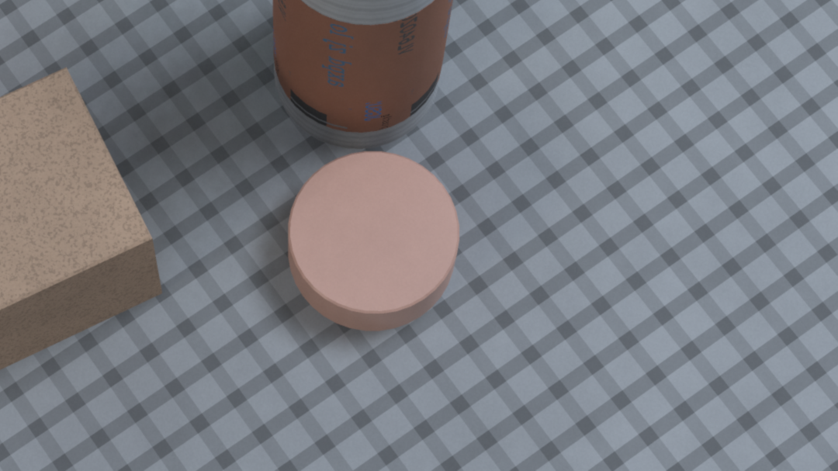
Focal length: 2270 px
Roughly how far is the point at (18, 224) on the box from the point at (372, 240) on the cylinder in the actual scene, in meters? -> 0.111 metres
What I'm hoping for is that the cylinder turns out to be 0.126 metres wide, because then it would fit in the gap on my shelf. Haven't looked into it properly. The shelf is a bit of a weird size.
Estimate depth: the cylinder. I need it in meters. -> 0.697 metres
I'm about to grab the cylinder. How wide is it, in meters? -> 0.052 metres
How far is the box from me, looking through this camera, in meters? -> 0.66 metres
